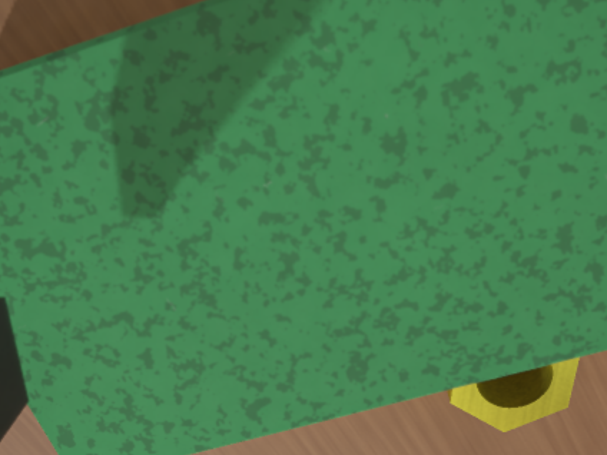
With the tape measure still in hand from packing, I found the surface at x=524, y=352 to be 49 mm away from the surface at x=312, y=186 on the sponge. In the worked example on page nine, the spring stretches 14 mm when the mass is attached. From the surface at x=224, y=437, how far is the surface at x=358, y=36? 78 mm
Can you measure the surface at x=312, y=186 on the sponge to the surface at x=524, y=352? 49 mm
